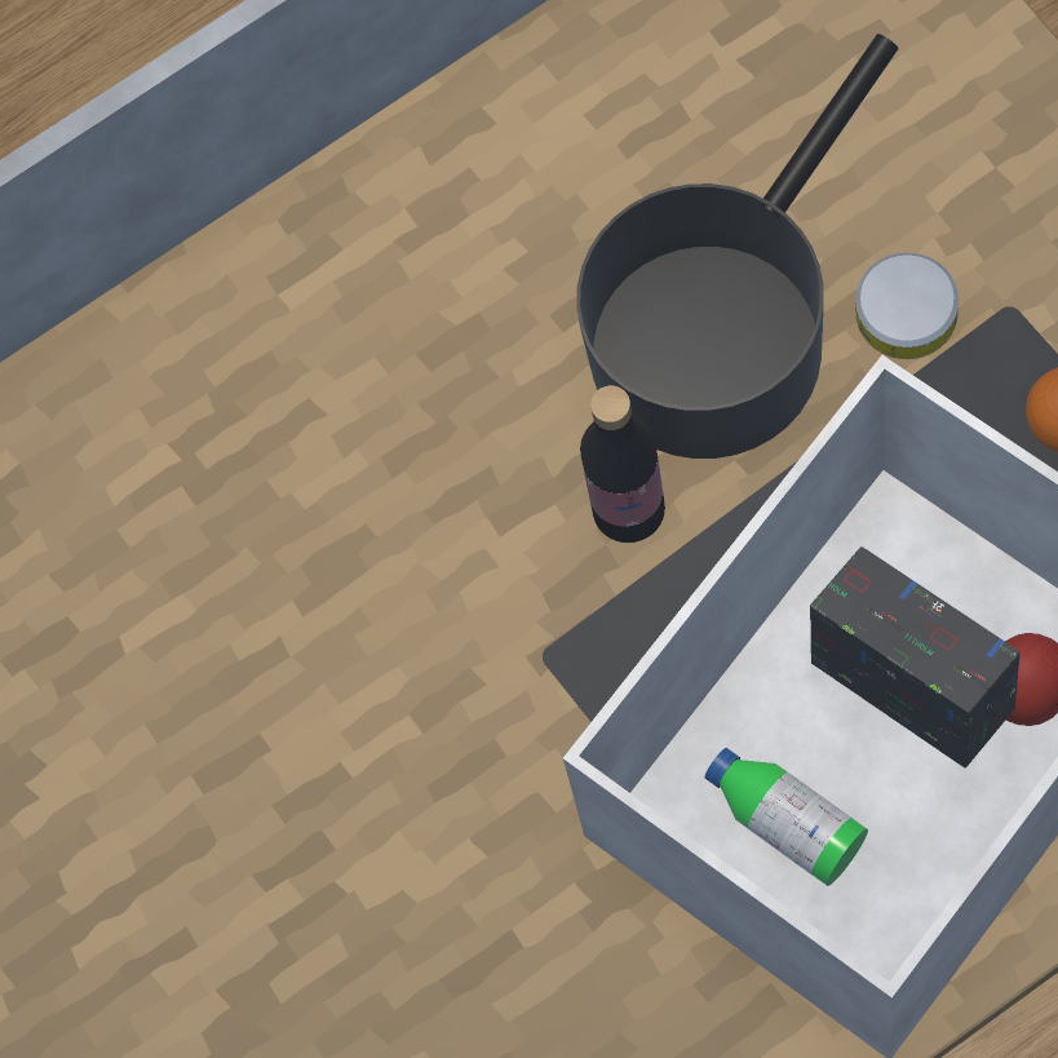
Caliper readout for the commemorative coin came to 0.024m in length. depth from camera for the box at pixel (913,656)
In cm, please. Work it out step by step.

Physical span ≈ 17.1 cm
Edge pixels: (821, 593), (1005, 718)
Apparent span = √((1005 − 821)² + (718 − 593)²) = 222 px
Focal length ≈ 3620 px
Depth = focal length × physical span ÷ apparent span = 3620 × 17.1 ÷ 222 = 278.8 cm
